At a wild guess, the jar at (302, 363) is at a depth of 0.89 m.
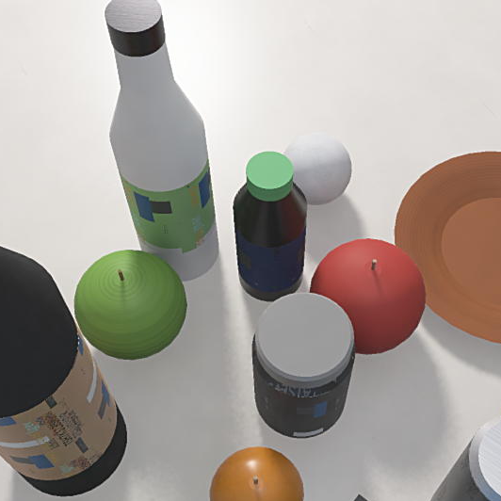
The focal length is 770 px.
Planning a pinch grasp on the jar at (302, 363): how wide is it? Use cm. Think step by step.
Depth: about 46.5 cm
Edge pixels: (253, 368), (353, 362)
Size in pixels = sqrt((353 - 253)^2 + (368 - 362)^2) = 100 px
True size = depth * size in pixels / focal length = 46.5 * 100 / 770 = 6.0 cm
